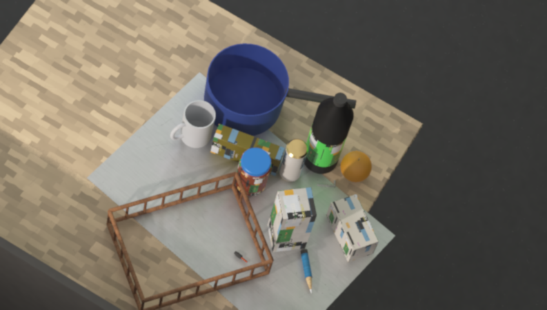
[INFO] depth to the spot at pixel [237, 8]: 5.66 m.
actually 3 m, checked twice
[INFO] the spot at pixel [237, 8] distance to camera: 3 m.
